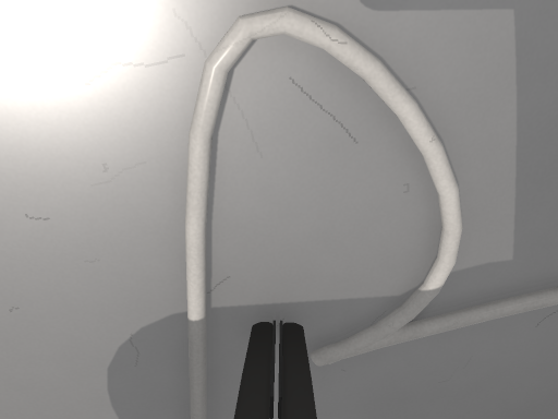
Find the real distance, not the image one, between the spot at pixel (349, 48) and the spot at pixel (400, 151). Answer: They're about 2.7 cm apart.
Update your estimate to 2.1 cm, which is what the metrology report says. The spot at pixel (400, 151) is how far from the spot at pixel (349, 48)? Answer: It comes to 2.1 cm.
